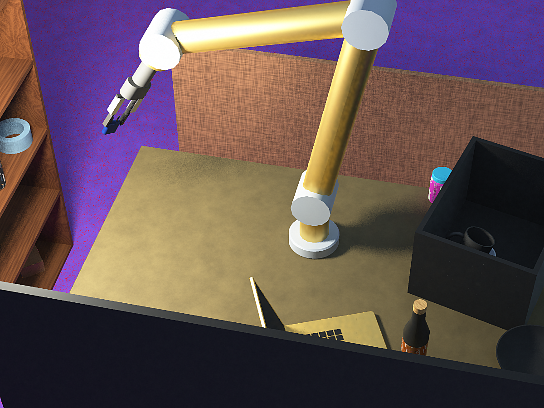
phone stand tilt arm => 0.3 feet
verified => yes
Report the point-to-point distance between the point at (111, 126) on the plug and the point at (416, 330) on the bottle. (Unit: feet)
3.1 feet
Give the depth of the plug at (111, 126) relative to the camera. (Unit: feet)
8.6 feet
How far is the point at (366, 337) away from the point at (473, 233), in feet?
1.2 feet
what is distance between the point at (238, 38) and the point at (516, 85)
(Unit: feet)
3.4 feet
